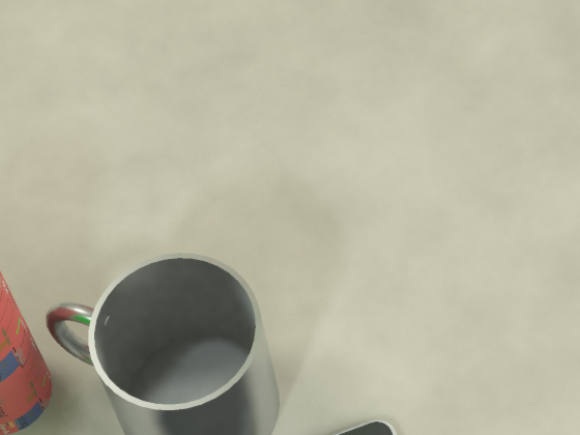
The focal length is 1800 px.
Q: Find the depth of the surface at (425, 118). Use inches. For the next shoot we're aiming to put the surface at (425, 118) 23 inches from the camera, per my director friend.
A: 42.3
